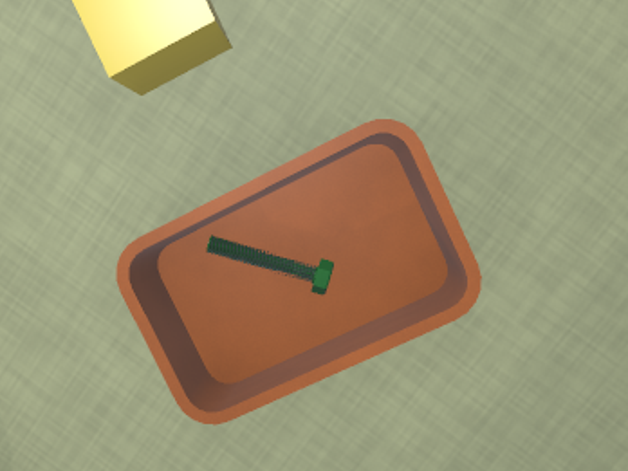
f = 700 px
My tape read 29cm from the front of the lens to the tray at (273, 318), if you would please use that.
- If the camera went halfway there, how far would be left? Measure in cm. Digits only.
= 14.5
